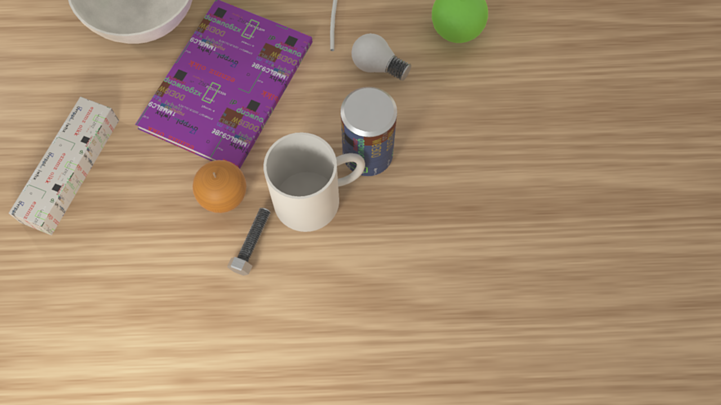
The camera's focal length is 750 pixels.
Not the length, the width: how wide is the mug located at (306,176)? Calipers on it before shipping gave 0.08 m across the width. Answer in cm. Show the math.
Actual span ~ 8.0 cm (given)
So the width is 8.0 cm.
